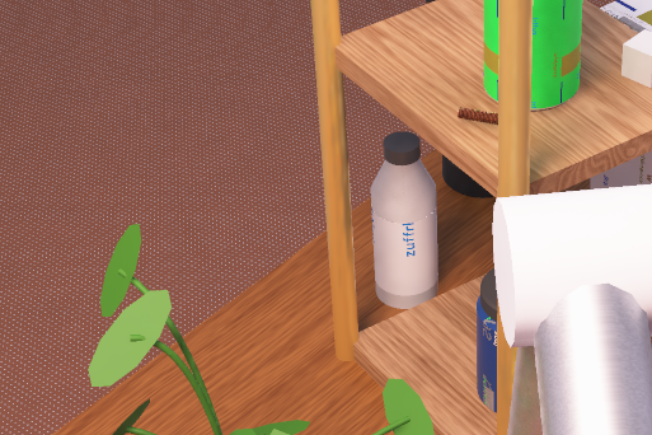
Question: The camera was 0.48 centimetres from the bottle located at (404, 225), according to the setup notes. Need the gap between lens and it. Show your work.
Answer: 0.48 centimetres can't be right, so I'll go by the picture.
Physical size ≈ 5.3 cm
Opposite edges: (373, 220), (436, 219)
Size in the image = √((436 − 373)² + (220 − 219)²) = 63 px
Focal length ≈ 1790 px
Distance = focal length × physical size / size in the image = 1790 × 5.3 / 63 = 150.6 cm
